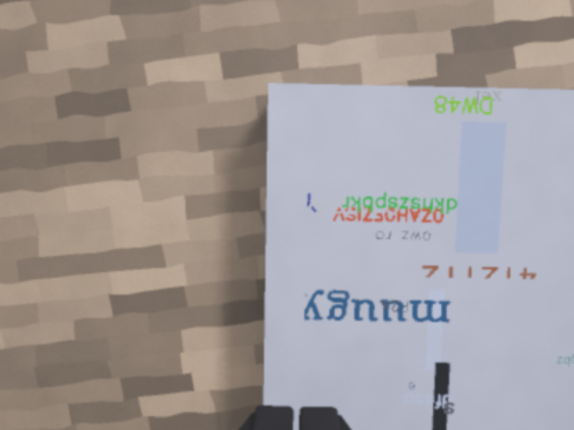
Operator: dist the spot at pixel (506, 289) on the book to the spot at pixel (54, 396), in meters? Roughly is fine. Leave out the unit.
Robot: 0.17
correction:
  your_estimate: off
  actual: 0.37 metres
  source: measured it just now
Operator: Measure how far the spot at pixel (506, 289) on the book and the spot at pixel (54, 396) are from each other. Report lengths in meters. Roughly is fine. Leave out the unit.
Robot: 0.37
